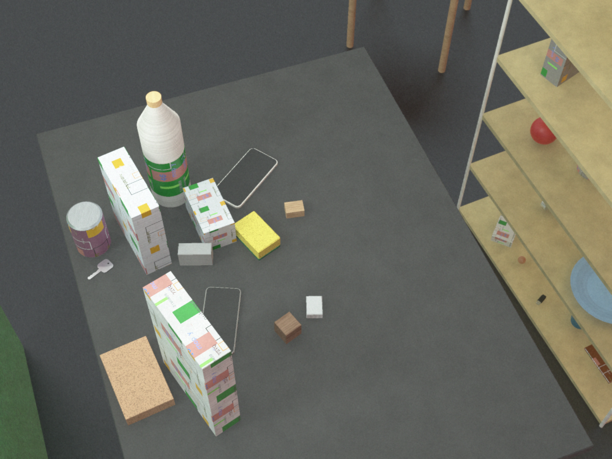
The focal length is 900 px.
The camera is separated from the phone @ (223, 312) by 1.8 meters.
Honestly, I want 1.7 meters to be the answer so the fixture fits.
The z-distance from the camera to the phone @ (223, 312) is 1.8 meters.
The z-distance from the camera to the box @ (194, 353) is 1.5 meters.
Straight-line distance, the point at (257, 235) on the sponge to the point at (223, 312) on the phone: 0.2 meters.
